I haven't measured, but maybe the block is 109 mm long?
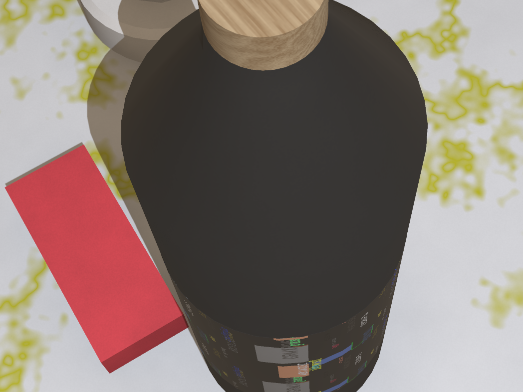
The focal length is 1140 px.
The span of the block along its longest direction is 102 mm.
